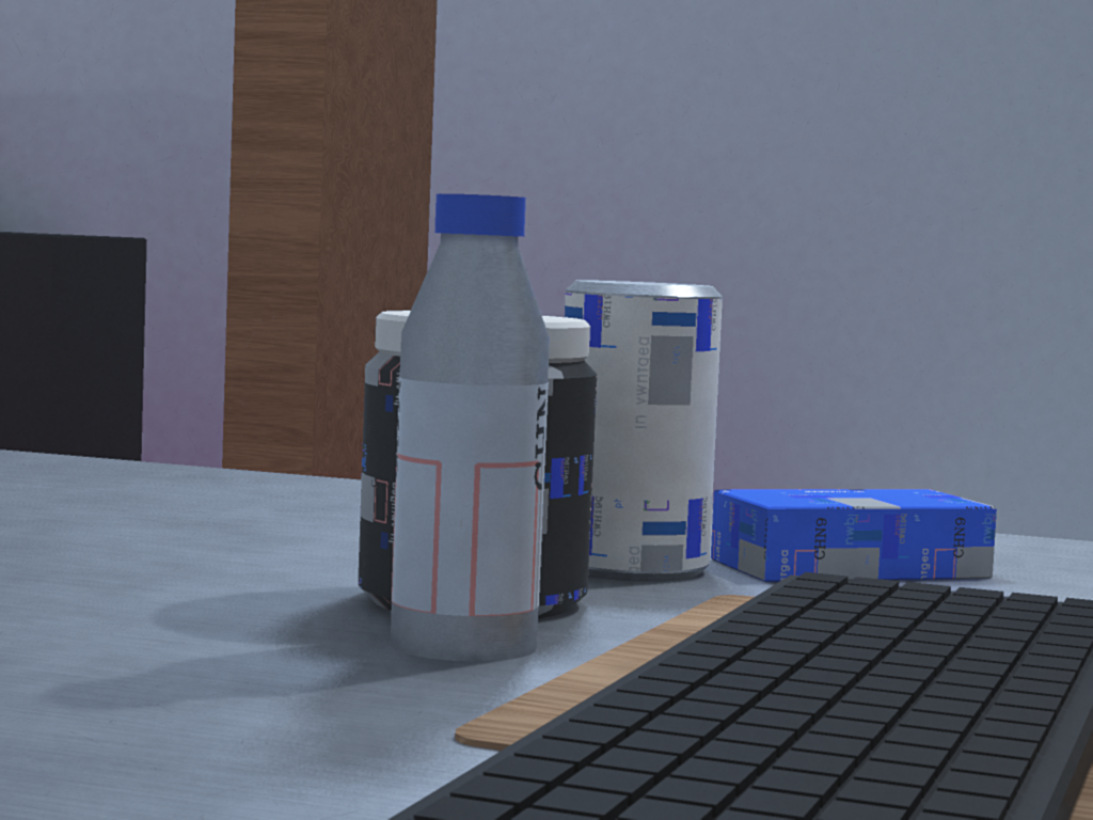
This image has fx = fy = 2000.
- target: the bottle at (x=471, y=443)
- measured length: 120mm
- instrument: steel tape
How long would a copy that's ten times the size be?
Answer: That would be 1200mm.
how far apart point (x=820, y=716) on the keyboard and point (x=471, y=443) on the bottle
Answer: 135mm
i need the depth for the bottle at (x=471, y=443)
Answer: The camera is 511mm from the bottle at (x=471, y=443).
